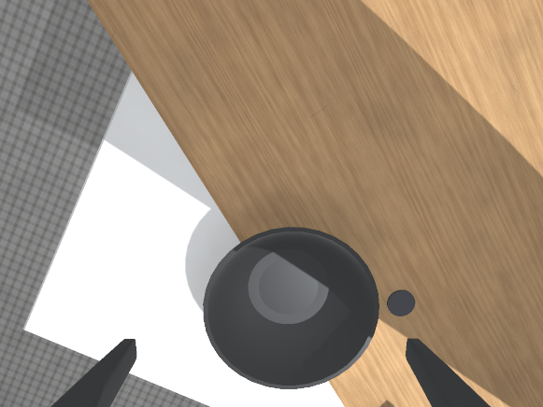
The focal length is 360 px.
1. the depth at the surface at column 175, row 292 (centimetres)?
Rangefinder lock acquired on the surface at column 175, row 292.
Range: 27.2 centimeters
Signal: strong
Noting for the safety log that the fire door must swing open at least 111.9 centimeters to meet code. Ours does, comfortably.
27.2
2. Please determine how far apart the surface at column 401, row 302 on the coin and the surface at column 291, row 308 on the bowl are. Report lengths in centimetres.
8.5
